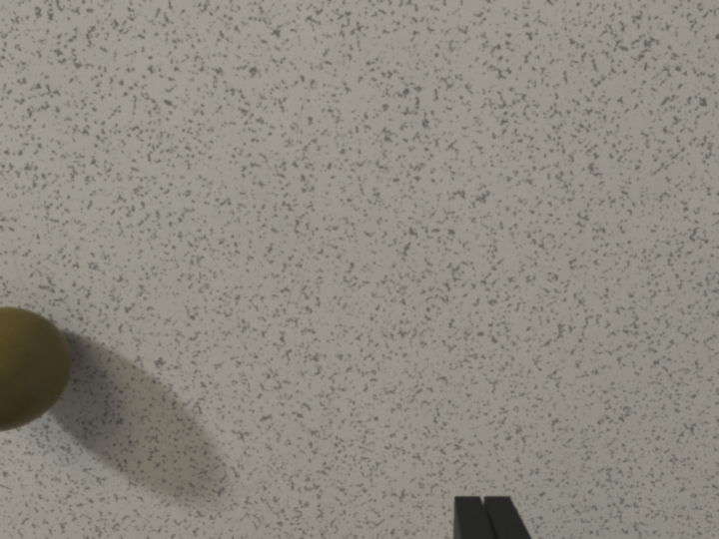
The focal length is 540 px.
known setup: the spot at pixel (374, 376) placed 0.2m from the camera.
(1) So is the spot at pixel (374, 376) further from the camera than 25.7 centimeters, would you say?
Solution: No
